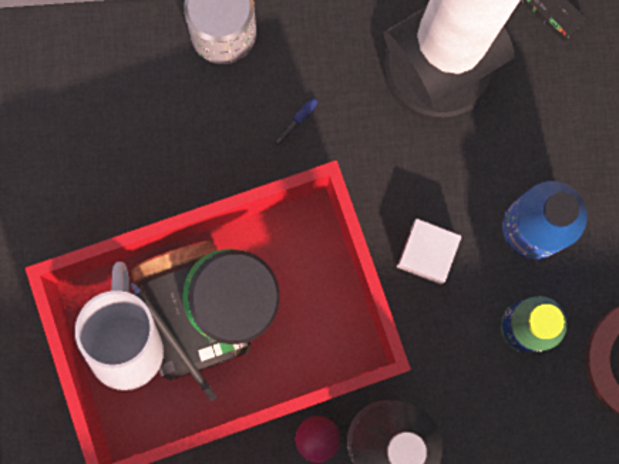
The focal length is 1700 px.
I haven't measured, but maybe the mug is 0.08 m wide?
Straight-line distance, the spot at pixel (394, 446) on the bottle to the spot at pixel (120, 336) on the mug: 0.34 m.
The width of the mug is 0.07 m.
